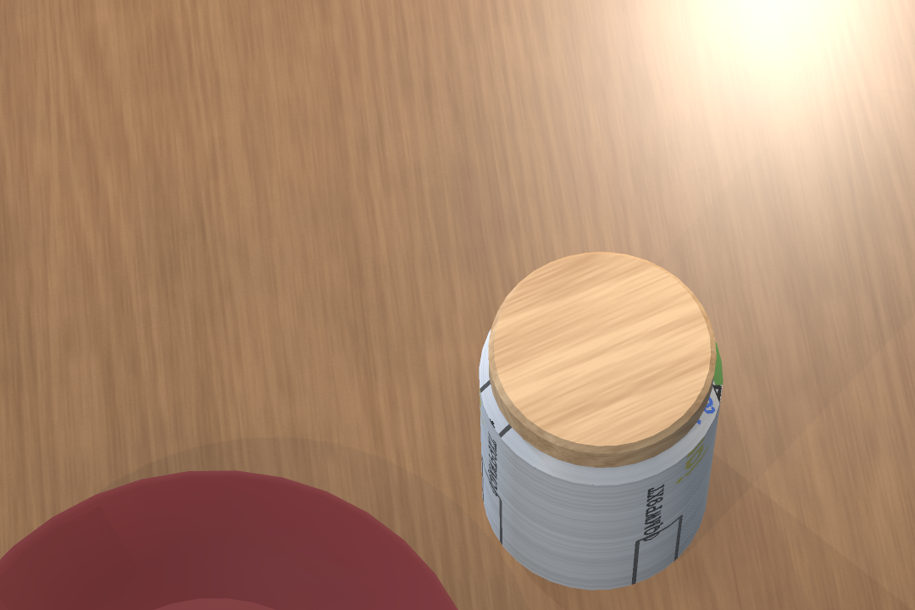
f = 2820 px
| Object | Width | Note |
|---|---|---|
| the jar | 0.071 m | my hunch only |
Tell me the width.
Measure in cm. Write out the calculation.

Depth ≈ 99.0 cm
Edges: (480, 420), (717, 420)
Apparent size = 717 − 480 = 237 px
Real size = depth × apparent size / focal length = 99.0 × 237 / 2820 = 8.3 cm
